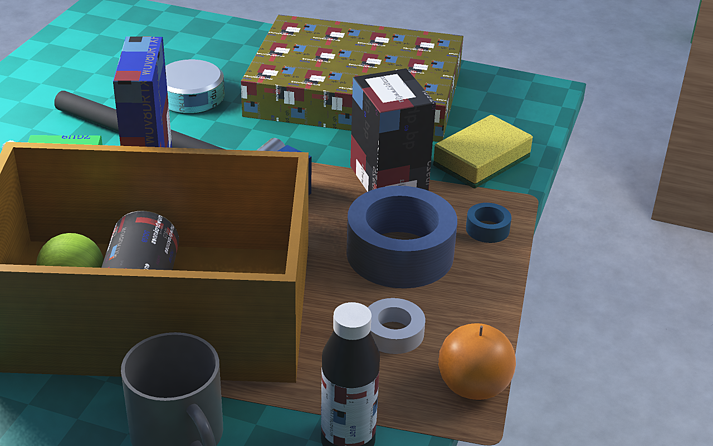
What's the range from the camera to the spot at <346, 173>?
50.6 inches
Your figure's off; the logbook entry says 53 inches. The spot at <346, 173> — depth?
53 inches
